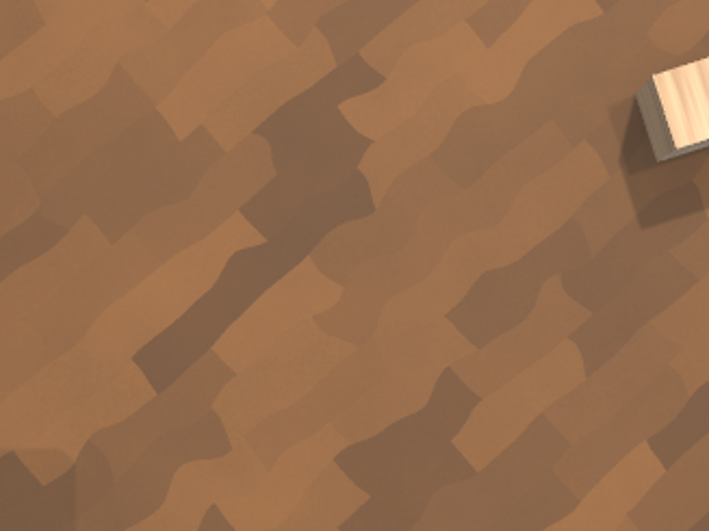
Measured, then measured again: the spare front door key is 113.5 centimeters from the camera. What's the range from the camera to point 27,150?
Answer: 22.7 centimeters
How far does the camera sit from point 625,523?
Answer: 21 centimeters
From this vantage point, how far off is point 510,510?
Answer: 21.3 centimeters
